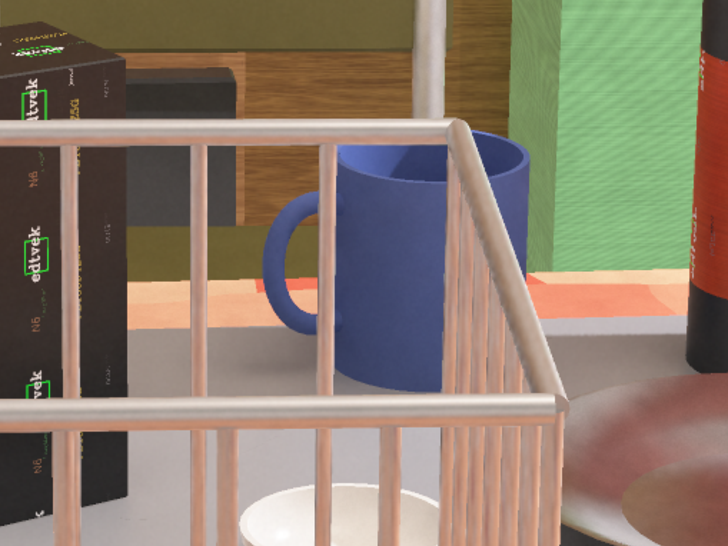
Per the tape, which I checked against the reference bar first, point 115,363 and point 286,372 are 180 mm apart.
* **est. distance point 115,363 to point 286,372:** 180 mm.
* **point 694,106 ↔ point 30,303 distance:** 2710 mm.
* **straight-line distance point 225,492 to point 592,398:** 554 mm.
